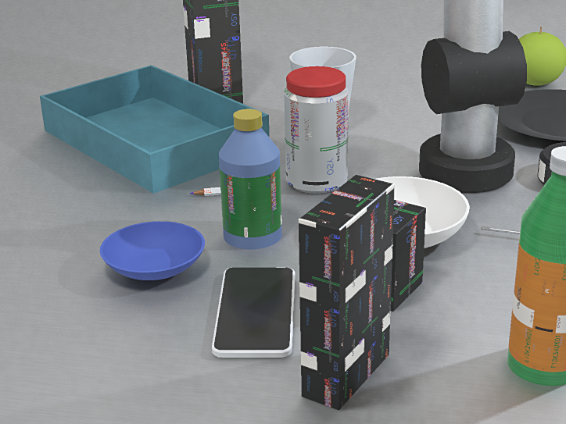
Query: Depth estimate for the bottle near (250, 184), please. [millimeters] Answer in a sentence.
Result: The bottle near (250, 184) sits about 1063 millimeters away.
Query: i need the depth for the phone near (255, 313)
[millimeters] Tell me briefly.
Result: About 971 millimeters.
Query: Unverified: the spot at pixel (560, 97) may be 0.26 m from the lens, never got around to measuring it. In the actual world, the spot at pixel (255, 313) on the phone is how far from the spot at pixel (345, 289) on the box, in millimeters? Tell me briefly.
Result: Estimated: 188 millimeters.
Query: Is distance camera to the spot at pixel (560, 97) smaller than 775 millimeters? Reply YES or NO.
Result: NO
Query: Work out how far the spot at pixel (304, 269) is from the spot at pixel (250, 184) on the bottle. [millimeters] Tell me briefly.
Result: Around 274 millimeters, point to point.
